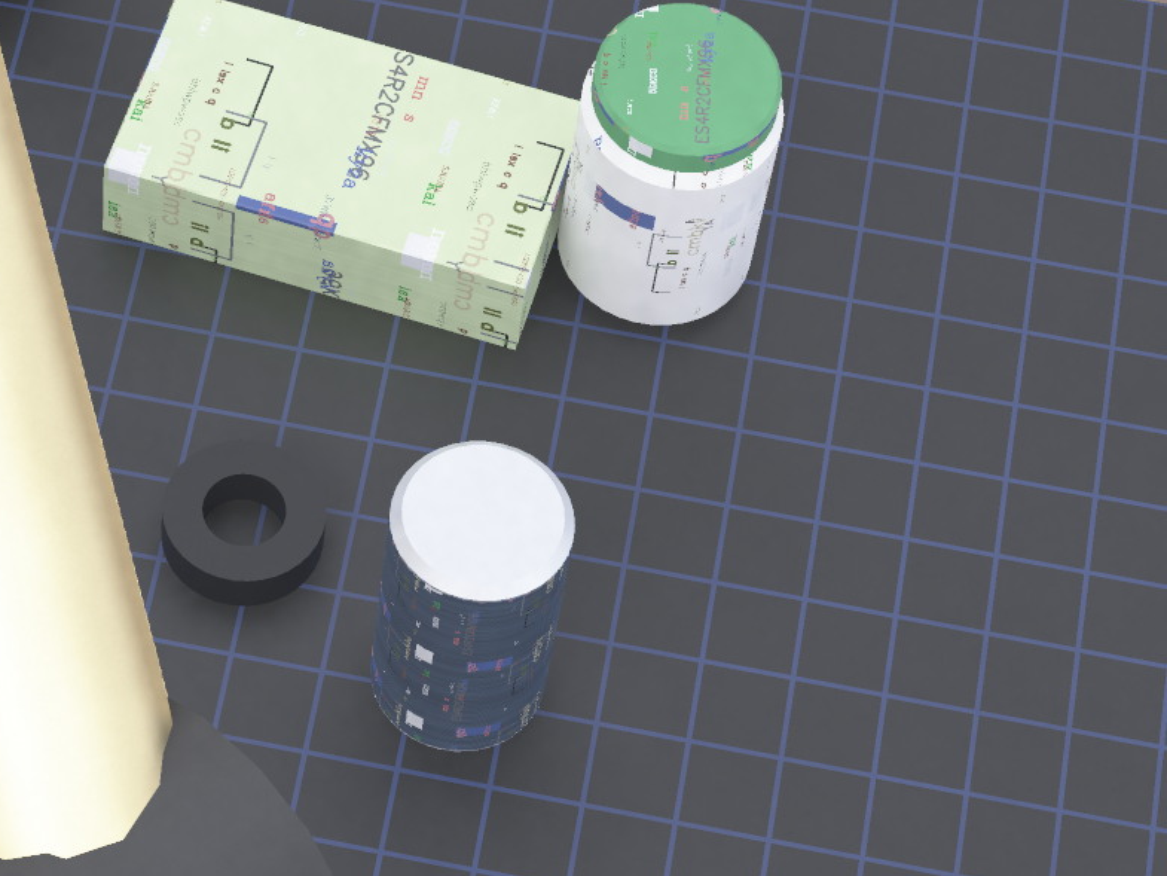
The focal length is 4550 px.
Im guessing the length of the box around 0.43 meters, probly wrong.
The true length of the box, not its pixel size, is 0.17 meters.
